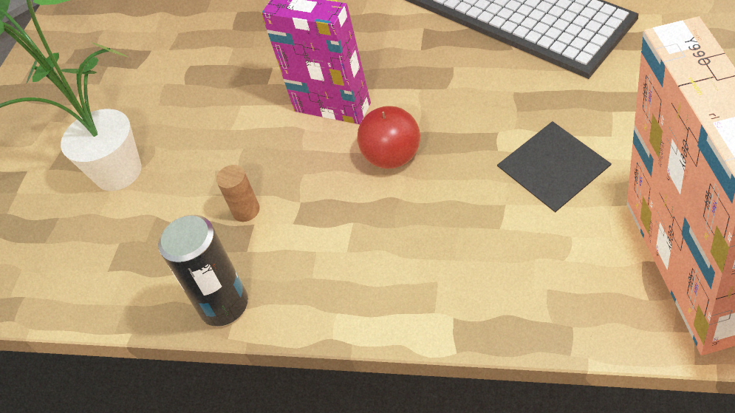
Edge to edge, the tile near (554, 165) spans 90 millimeters.
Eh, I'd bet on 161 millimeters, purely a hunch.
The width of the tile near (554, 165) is 90 millimeters.
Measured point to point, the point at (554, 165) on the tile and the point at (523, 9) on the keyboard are 258 millimeters apart.
